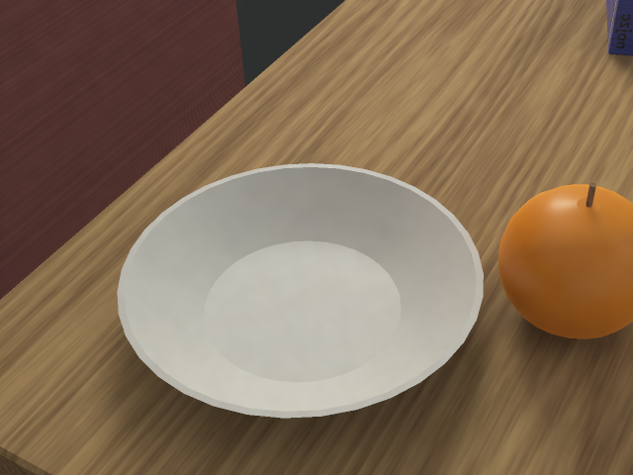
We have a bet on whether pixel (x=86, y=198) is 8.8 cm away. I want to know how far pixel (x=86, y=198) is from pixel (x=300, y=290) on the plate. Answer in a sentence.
The direct distance between pixel (x=300, y=290) on the plate and pixel (x=86, y=198) works out to 64.6 cm.

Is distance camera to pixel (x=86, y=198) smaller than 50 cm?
No

